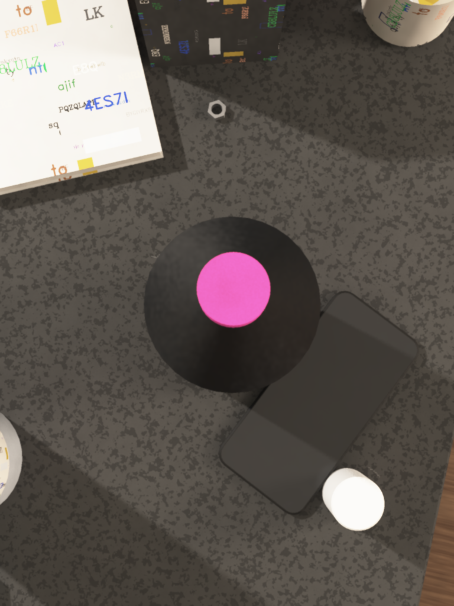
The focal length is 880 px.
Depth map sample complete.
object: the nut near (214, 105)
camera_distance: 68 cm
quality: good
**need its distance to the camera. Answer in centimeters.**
I'll go with the given 68 cm.

